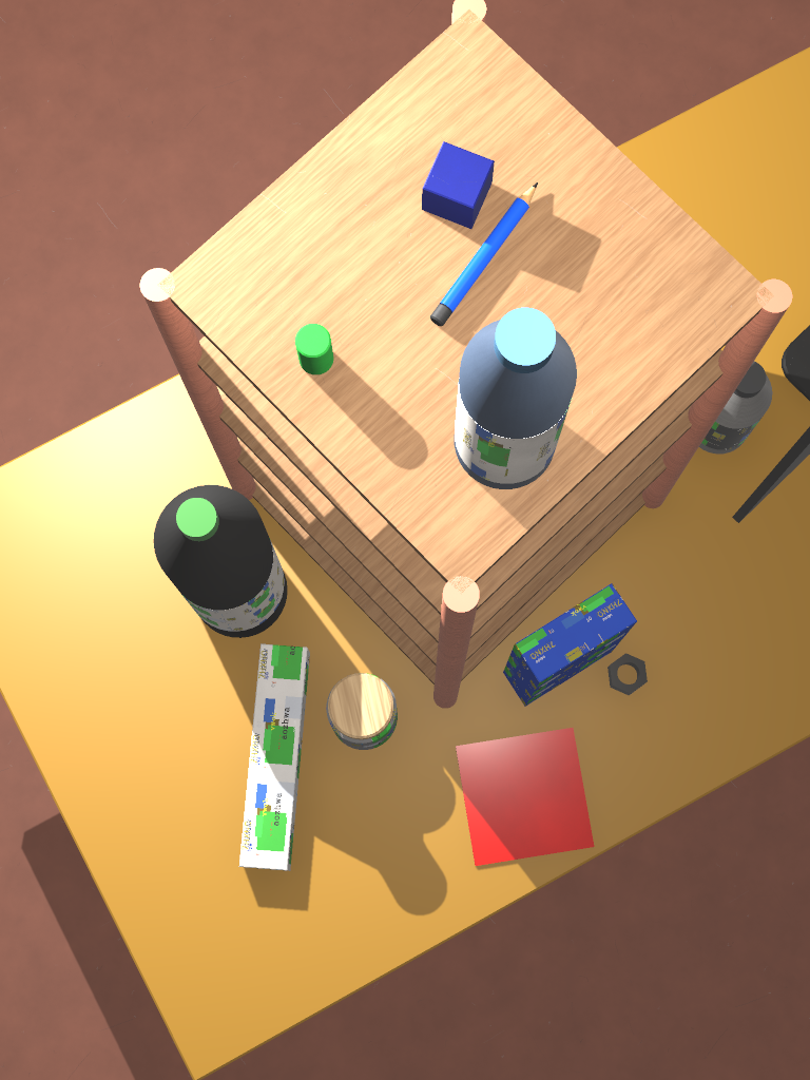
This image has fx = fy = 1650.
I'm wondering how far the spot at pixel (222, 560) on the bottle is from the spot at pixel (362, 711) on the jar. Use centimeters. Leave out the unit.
21.9

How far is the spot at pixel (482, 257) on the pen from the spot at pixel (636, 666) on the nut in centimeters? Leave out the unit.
58.4

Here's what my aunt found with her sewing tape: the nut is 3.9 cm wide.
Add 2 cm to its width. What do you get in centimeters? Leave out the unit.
5.9

